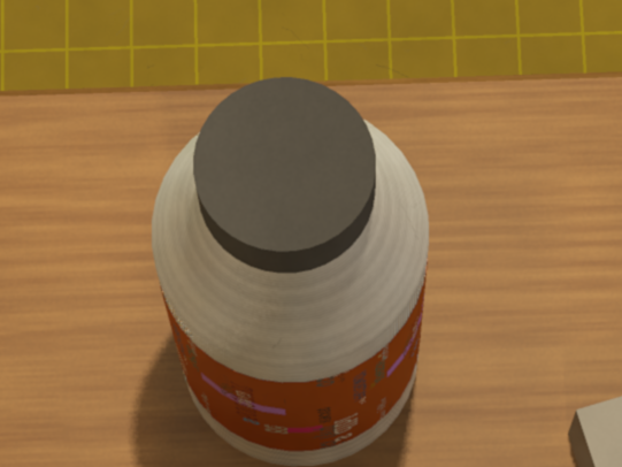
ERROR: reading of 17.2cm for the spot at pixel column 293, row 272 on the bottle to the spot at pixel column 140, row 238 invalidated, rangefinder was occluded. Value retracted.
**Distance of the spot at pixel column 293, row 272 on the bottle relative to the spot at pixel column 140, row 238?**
12.3cm

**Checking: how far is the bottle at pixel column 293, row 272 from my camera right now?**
43.6cm

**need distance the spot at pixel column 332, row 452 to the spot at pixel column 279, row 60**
88.2cm

